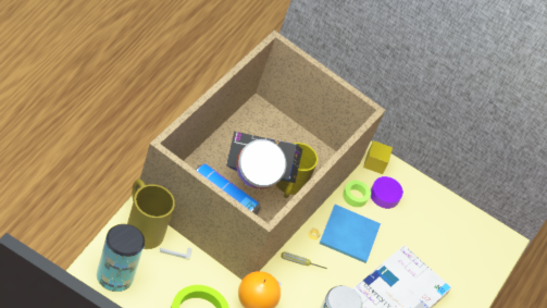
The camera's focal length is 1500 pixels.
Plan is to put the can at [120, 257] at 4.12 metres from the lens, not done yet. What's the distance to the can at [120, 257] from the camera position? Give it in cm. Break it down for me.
Actual size ≈ 6.4 cm
Edge pixels: (102, 252), (138, 263)
Size in the image = √((138 − 102)² + (263 − 252)²) = 38 px
Distance from the camera = focal length × actual size / size in the image = 1500 × 6.4 / 38 = 252.6 cm
